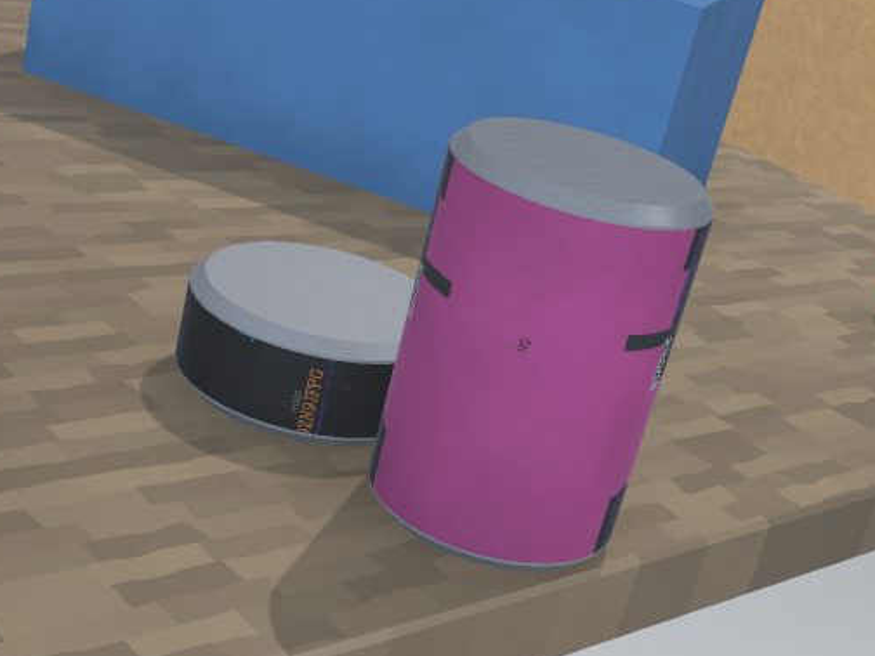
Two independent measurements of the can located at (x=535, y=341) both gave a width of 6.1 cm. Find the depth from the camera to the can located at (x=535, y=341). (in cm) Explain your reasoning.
Physical size ≈ 6.1 cm (your figure)
Edges: (406, 314), (660, 378)
Apparent size = √((660 - 406)² + (378 - 314)²) = 262 px
Focal length ≈ 1620 px
Distance from the camera = focal length · physical size / apparent size = 1620 · 6.1 / 262 = 37.7 cm
